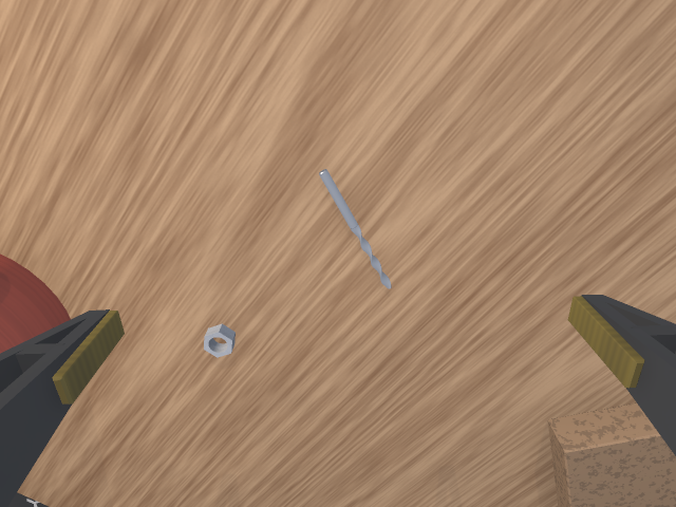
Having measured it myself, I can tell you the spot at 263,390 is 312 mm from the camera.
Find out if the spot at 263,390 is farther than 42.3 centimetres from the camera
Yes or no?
No
